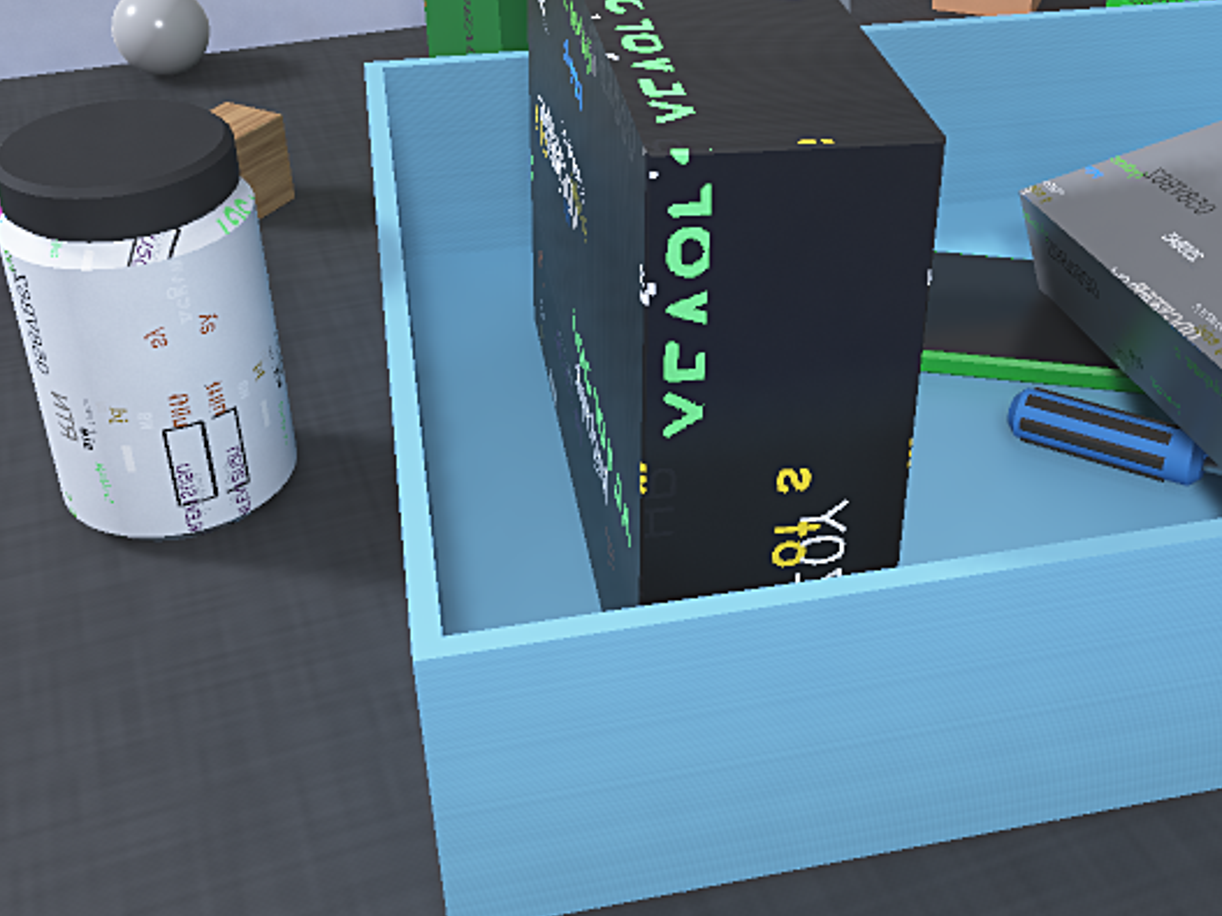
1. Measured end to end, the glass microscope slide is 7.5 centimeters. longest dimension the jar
11.7 centimeters.
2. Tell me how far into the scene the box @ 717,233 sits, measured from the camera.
32.1 centimeters.
